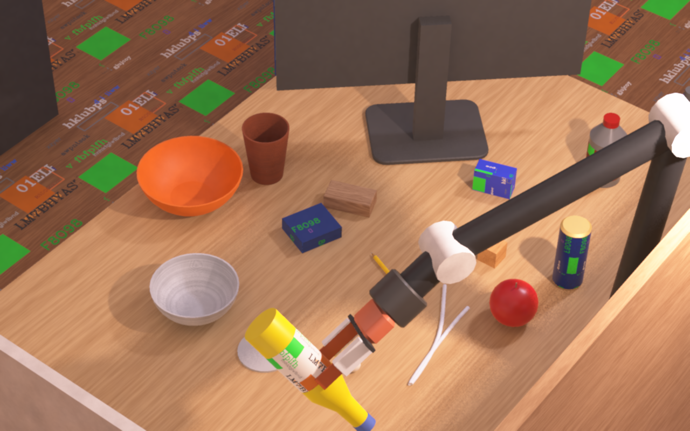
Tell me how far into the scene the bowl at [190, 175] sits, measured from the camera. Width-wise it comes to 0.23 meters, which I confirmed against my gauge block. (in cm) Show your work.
Real size ≈ 23.0 cm, as given
Edges: (137, 176), (241, 176)
Apparent size = 241 − 137 = 104 px
Focal length ≈ 1560 px
Distance from the camera = focal length × real size / apparent size = 1560 × 23.0 / 104 = 345.0 cm
